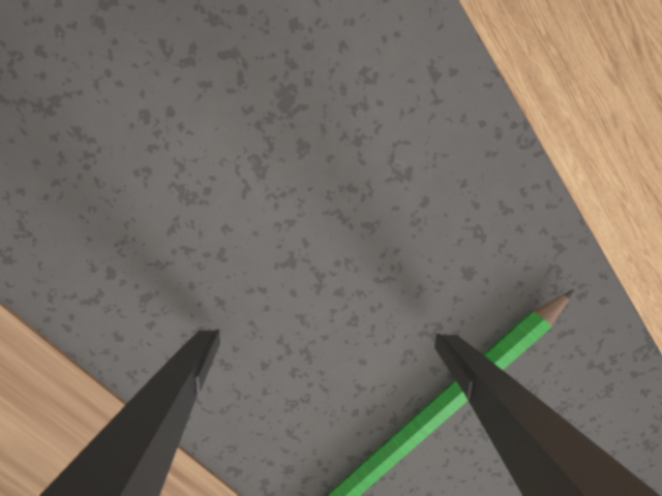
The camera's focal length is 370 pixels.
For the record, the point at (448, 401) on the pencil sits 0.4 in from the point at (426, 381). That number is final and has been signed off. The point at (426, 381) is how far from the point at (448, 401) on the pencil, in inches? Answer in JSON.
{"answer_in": 0.4}
